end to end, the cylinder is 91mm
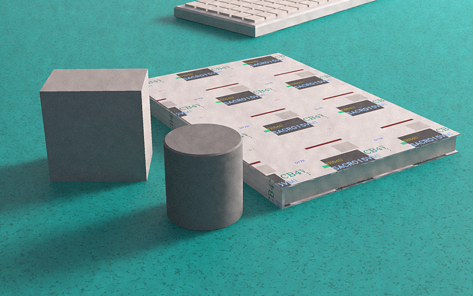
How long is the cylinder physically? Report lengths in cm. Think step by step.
Real size = 9.1 cm (from the question)
So the length is 9.1 cm.
